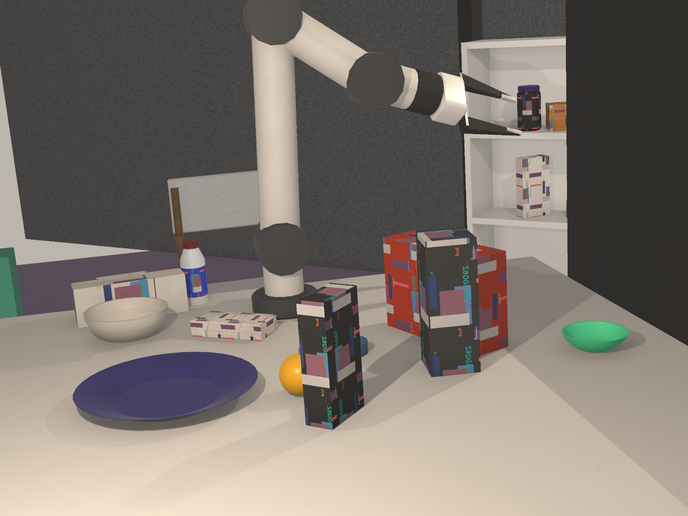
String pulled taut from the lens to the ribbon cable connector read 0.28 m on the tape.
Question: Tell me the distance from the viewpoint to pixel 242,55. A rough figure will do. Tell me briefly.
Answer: Somewhere near 5.4 m.

